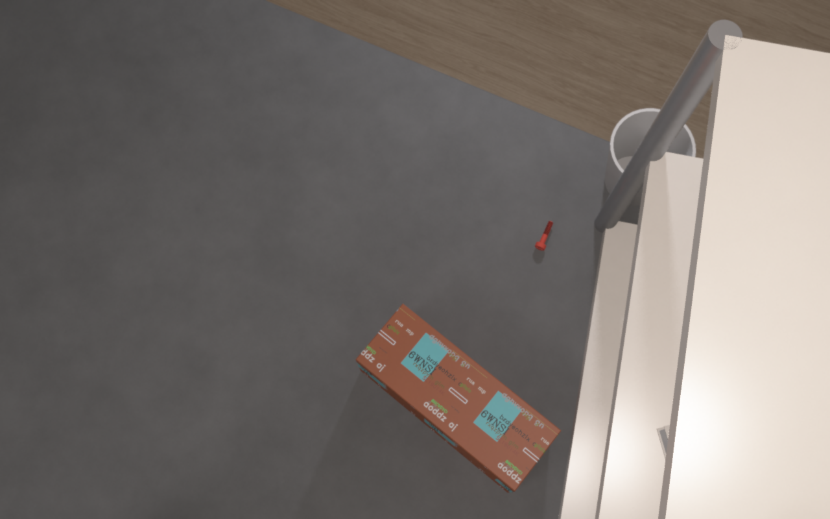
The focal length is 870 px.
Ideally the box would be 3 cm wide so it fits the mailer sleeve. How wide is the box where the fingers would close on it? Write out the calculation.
Depth ≈ 80.2 cm
Edge pixels: (431, 429), (482, 367)
Apparent span = √((482 - 431)² + (429 - 367)²) = 80 px
Real span = depth · apparent span / focal length = 80.2 · 80 / 870 = 7.4 cm
